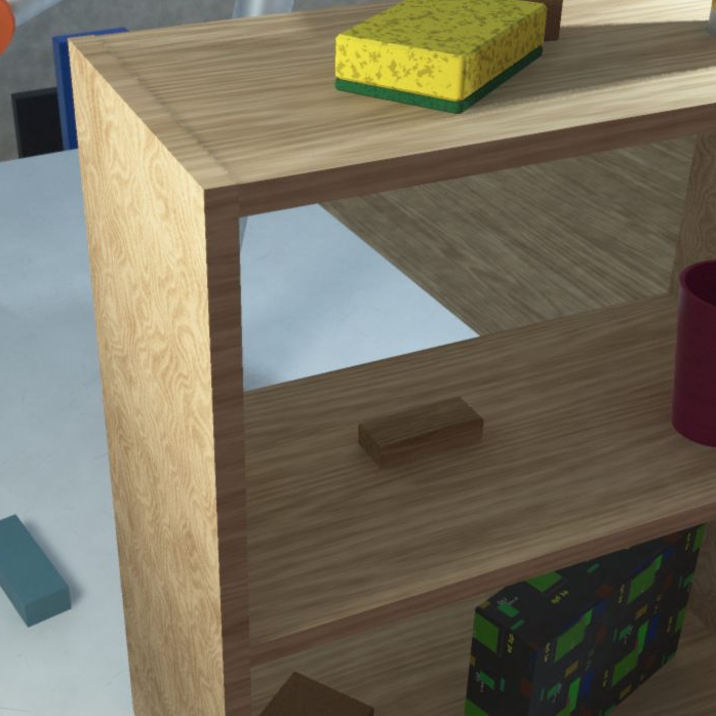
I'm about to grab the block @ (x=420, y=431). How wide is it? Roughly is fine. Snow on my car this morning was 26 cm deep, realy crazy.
3 cm
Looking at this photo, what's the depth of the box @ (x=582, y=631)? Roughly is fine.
87 cm
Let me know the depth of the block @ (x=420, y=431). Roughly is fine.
81 cm
